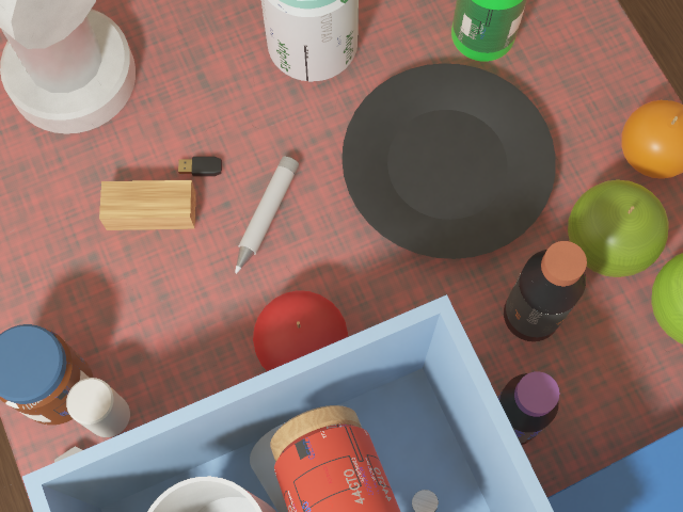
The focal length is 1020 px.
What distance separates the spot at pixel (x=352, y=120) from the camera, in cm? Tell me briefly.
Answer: Seen from the camera, the spot at pixel (x=352, y=120) lies at a depth of 90.4 cm.
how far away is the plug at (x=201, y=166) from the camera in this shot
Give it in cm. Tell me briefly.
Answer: Along the camera's viewing axis, the plug at (x=201, y=166) is 89.8 cm out.
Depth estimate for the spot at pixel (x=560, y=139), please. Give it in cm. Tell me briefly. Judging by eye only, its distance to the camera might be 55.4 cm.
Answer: Relative to the camera, the spot at pixel (x=560, y=139) sits at a depth of 91.5 cm.
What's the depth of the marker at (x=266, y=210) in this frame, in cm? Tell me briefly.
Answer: The camera is separated from the marker at (x=266, y=210) by 87.7 cm.
